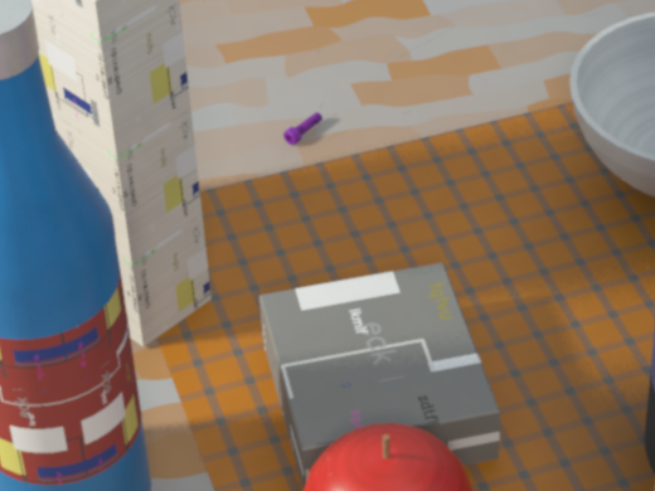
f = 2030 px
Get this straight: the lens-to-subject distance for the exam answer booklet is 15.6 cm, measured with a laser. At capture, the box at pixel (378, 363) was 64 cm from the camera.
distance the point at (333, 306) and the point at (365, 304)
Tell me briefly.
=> 1.1 cm
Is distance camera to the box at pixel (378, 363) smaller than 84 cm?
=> yes
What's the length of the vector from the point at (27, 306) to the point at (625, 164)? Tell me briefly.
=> It comes to 23.9 cm.
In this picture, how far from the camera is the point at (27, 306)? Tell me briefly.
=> That's 54.8 cm.
